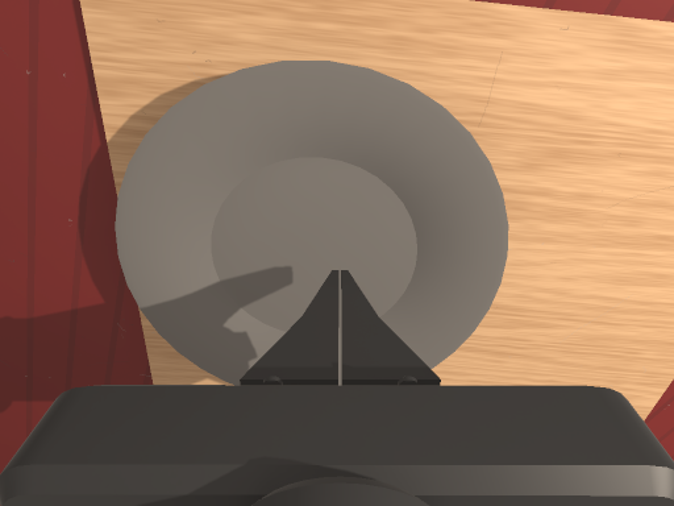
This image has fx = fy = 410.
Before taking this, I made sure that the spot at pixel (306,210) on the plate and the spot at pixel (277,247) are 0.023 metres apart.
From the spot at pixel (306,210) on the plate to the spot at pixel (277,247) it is 0.023 metres.
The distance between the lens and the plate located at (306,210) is 0.178 metres.
